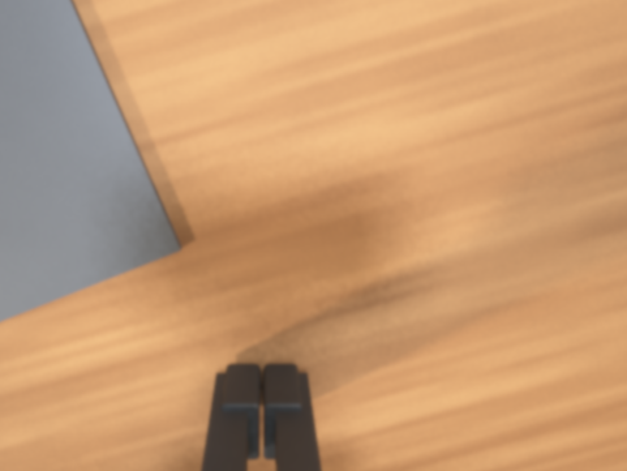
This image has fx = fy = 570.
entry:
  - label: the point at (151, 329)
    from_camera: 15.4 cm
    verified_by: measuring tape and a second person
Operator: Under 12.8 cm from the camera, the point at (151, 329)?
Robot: no
